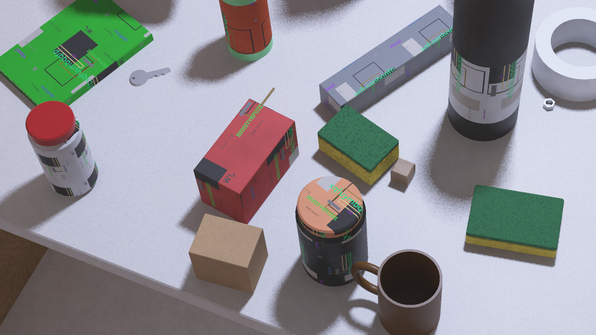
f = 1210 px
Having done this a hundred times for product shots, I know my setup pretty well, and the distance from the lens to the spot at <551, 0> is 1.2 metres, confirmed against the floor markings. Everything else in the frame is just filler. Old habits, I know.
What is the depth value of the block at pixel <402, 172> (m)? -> 1.09 metres
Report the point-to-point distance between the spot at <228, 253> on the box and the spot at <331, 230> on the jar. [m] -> 0.1 metres
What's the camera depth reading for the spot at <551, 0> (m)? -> 1.2 metres
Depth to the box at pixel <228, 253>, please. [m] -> 1.02 metres
